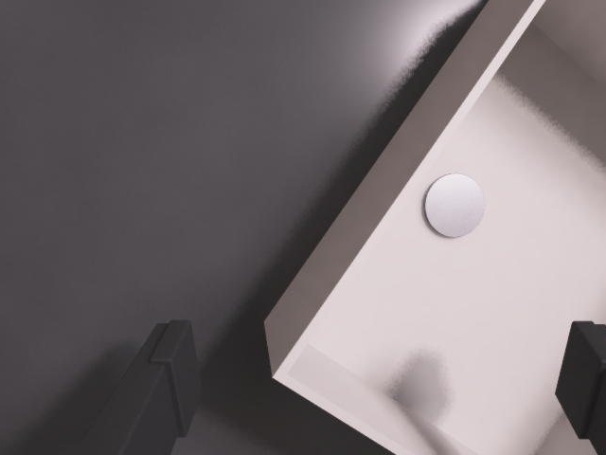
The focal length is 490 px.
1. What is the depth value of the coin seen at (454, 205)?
18.1 cm.
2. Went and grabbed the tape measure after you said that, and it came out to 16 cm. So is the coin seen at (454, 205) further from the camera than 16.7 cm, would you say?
No.
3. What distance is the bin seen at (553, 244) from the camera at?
16.7 cm.
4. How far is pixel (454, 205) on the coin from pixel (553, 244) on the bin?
4.1 cm.
